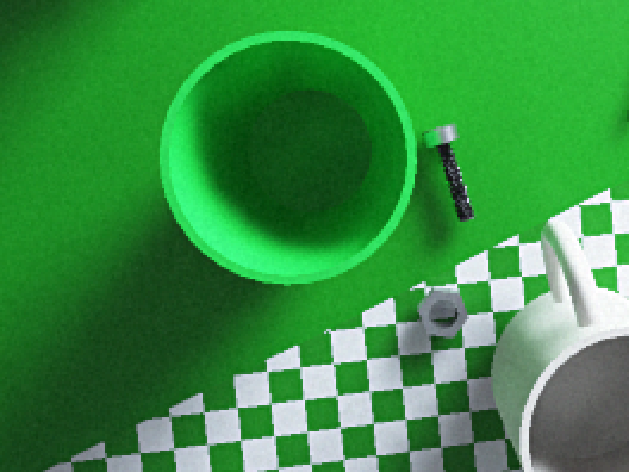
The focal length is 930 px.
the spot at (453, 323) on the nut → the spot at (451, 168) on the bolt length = 6.7cm
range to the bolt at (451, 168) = 38.9cm
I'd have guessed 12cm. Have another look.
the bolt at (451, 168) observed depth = 38.9cm
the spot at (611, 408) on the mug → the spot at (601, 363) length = 2.1cm
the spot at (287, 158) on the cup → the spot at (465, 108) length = 8cm
